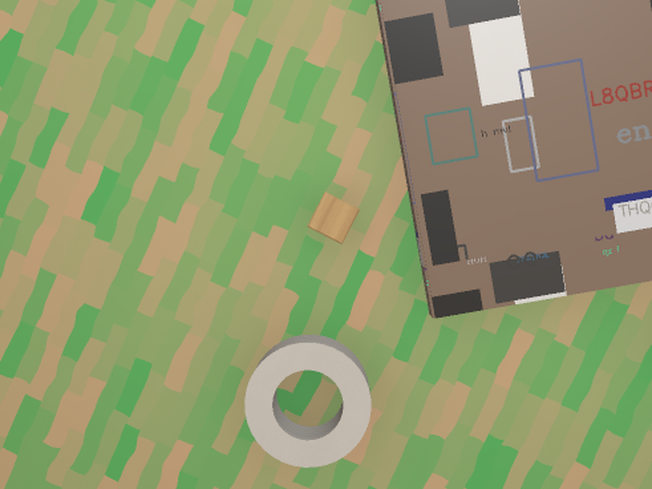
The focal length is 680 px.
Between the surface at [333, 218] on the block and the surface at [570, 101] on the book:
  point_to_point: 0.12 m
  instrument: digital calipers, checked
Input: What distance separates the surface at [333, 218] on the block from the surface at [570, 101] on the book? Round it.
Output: 0.12 m.
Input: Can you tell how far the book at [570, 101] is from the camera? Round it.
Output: 0.31 m.
